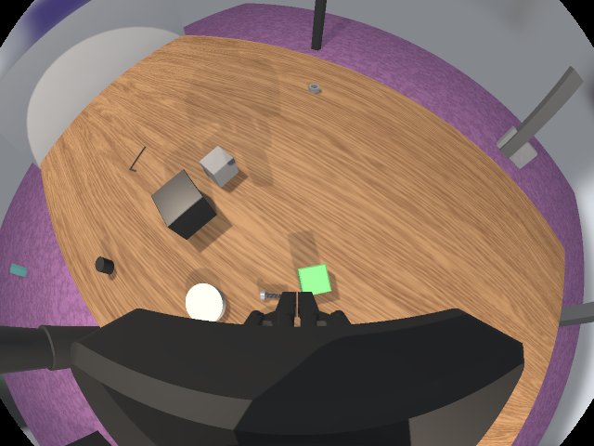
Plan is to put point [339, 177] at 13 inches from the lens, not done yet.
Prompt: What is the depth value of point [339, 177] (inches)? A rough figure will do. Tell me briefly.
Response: Close to 11 inches.

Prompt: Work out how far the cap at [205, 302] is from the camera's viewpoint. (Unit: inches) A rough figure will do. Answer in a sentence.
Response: The depth is 8 inches.

